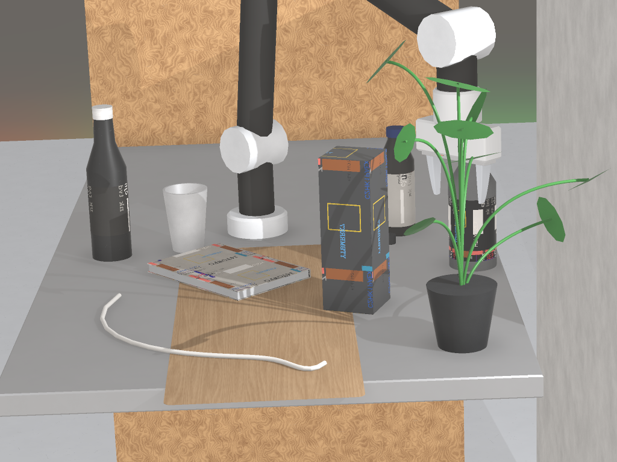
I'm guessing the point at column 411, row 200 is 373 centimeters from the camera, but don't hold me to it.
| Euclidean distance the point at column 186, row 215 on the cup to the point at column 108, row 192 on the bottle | 12 centimeters. |
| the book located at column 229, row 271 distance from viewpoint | 261 centimeters. |
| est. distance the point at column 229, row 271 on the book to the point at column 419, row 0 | 48 centimeters. |
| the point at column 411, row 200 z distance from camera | 279 centimeters. |
